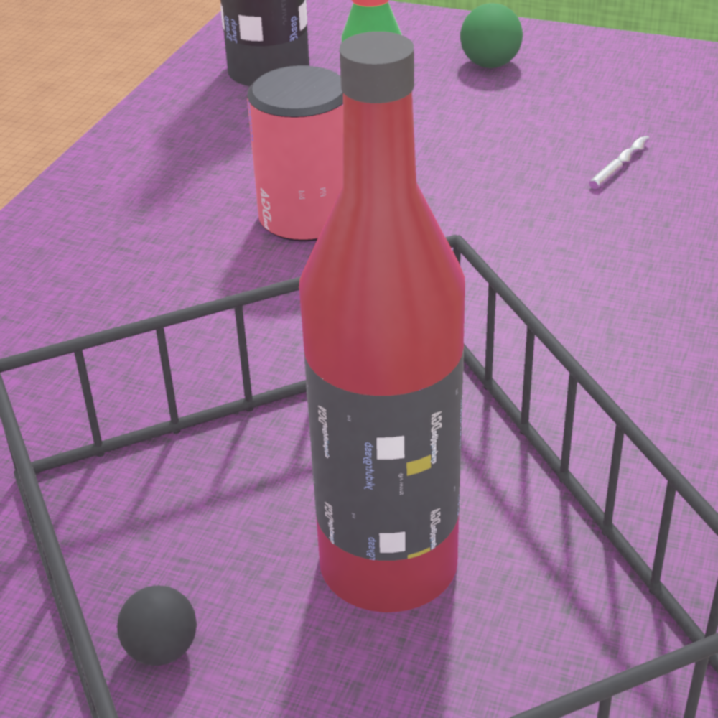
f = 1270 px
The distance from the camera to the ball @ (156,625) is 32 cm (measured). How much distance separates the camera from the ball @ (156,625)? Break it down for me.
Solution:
Depth = 32.0 cm (as stated)
No estimate is needed, so the answer is 32.0 cm.
